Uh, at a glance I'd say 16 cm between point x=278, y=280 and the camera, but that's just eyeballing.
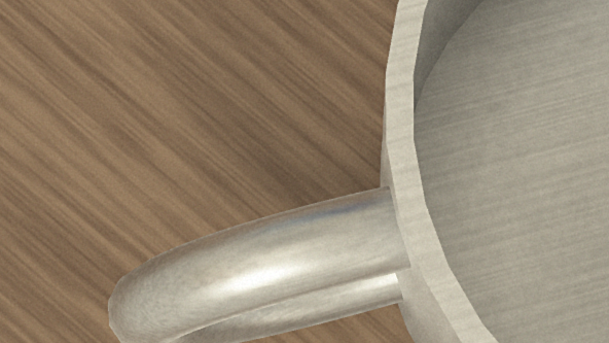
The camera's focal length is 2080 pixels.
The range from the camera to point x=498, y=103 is 30.4 cm.
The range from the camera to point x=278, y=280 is 23.4 cm.
